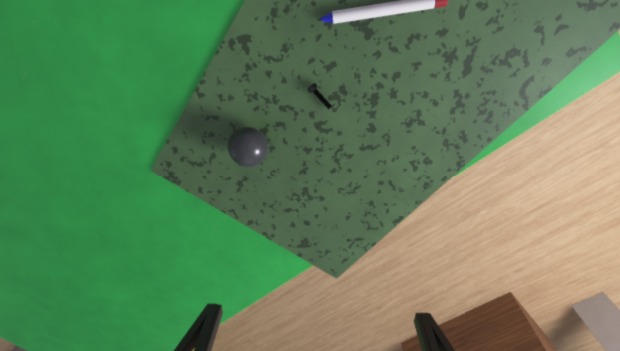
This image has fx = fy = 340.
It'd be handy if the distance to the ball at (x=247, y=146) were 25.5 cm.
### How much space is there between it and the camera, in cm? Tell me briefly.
Around 34.6 cm.

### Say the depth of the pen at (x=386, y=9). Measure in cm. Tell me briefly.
The pen at (x=386, y=9) sits about 31.1 cm away.

